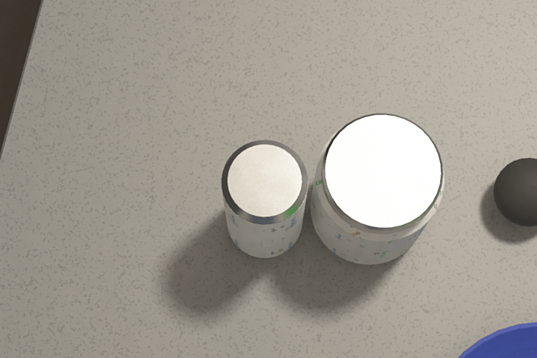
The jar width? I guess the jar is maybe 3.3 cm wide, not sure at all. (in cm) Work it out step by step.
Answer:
Depth ≈ 79.1 cm
Edge pixels: (321, 152), (427, 223)
Size in the image = √((427 − 321)² + (223 − 152)²) = 128 px
Focal length ≈ 1250 px
Physical size = depth × size in the image ÷ focal length = 79.1 × 128 ÷ 1250 = 8.1 cm
